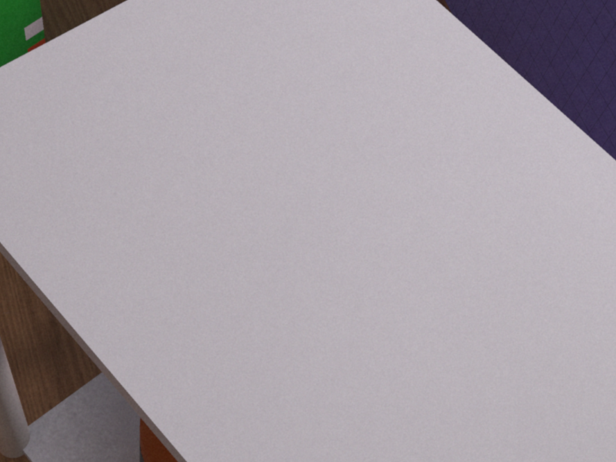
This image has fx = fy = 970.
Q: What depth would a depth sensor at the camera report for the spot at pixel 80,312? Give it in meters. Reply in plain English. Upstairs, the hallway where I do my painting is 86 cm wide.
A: The spot at pixel 80,312 sits 0.278 metres from the camera.
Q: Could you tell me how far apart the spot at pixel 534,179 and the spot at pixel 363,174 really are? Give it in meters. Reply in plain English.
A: A string stretched from the spot at pixel 534,179 to the spot at pixel 363,174 would measure 0.059 metres.
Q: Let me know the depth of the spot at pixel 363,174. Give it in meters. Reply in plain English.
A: Seen from the camera, the spot at pixel 363,174 lies at a depth of 0.316 metres.
